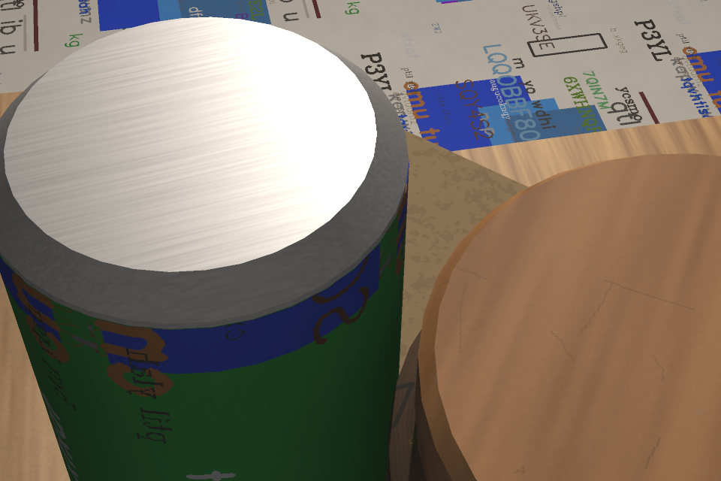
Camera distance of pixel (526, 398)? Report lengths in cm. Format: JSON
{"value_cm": 15}
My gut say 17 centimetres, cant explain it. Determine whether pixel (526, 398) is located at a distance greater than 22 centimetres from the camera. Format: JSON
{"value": false}
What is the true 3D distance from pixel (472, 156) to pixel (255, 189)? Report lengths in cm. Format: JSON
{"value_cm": 20}
